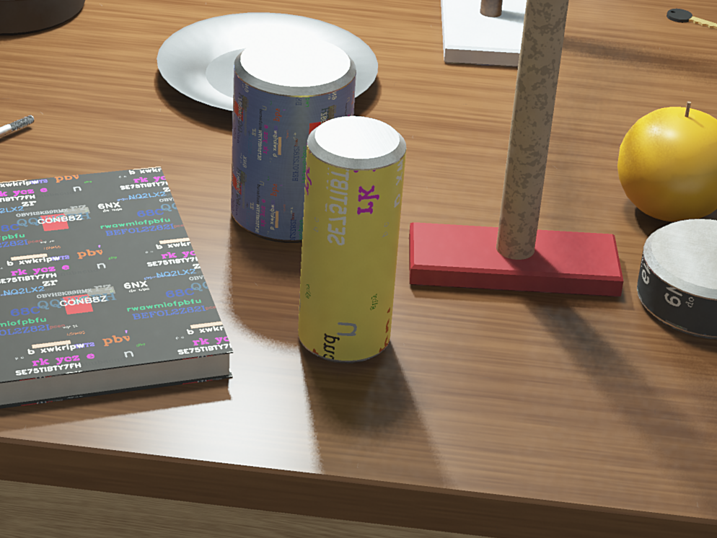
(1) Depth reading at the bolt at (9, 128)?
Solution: I'd say 117cm.
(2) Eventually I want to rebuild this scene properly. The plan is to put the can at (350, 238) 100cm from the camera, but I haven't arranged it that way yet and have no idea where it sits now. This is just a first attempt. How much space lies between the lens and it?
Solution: 93cm from the camera.
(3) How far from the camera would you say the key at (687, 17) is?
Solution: 138cm from the camera.
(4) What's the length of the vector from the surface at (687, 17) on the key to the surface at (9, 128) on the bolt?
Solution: I get 55cm.
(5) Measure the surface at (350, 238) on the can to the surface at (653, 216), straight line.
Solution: roughly 27cm
